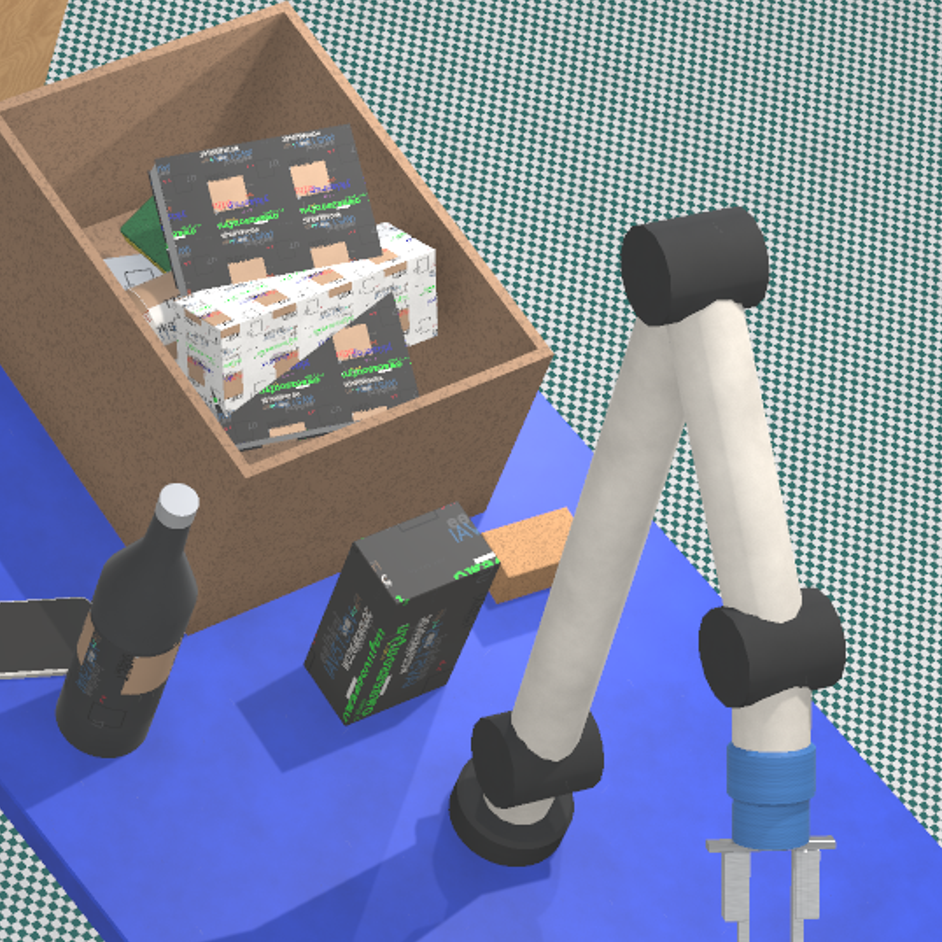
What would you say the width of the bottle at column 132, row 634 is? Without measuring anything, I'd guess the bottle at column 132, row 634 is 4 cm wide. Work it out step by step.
Distance ~ 379.3 cm
Edge pixels: (91, 603), (182, 636)
Apparent span = sqrt((182 - 91)**2 + (636 - 603)**2) = 97 px
Focal length ~ 4970 px
Actual span = distance * apparent span / focal length = 379.3 * 97 / 4970 = 7.4 cm
